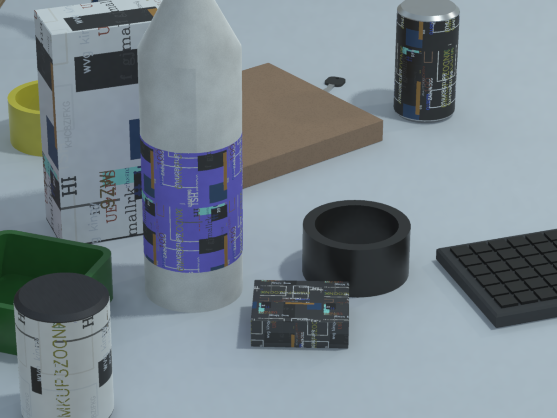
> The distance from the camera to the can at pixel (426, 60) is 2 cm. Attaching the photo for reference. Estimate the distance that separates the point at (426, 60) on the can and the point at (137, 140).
0.38 meters
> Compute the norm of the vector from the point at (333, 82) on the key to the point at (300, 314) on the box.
0.55 meters
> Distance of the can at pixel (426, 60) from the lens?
About 1.97 meters, going by the photo. Is 2 cm a typo?
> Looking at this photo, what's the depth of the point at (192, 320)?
1.64 meters
